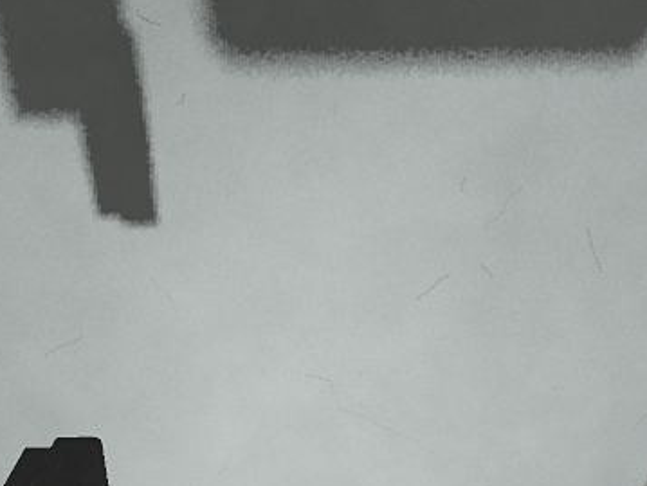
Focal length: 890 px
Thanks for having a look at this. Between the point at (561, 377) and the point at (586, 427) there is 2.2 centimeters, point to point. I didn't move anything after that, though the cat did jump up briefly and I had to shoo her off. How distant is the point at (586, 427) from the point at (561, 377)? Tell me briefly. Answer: It comes to 2.2 centimeters.
